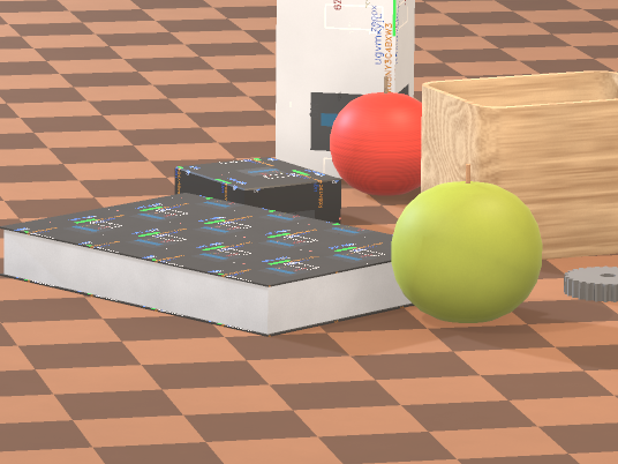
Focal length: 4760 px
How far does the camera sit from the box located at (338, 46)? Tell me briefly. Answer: Approximately 9.5 ft.
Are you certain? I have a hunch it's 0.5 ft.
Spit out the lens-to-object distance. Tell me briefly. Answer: Depth: 9.5 ft.
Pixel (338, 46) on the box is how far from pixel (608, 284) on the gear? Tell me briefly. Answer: Roughly 1.2 ft.
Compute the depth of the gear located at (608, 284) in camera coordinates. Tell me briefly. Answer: I'd estimate 8.5 ft.
